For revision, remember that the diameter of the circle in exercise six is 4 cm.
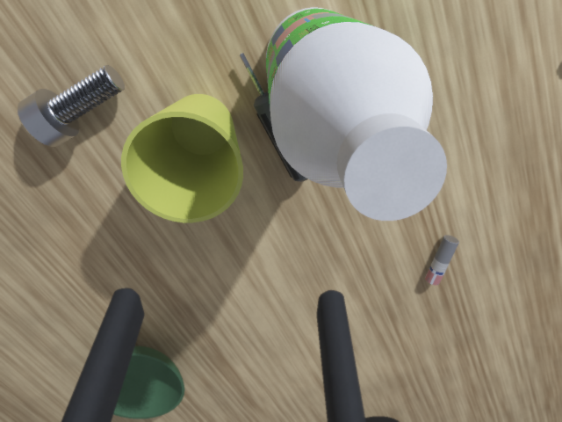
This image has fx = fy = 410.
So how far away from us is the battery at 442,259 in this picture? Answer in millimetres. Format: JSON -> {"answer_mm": 383}
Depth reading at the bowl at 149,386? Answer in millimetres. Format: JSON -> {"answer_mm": 459}
